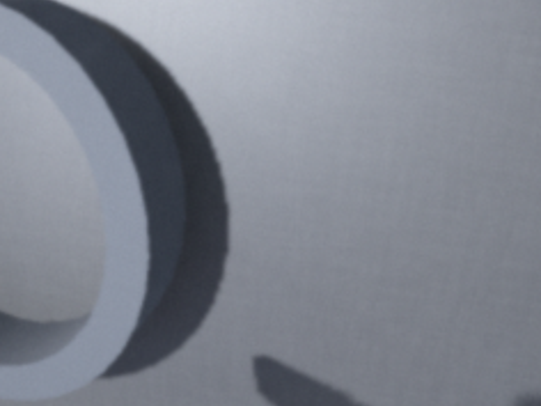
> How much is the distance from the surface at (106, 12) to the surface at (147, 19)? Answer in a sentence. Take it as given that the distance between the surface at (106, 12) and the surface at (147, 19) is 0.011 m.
I get 0.011 m.
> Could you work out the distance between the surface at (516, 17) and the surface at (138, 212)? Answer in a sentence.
I get 0.092 m.
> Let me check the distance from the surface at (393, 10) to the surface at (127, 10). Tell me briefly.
Straight line: 0.063 m.
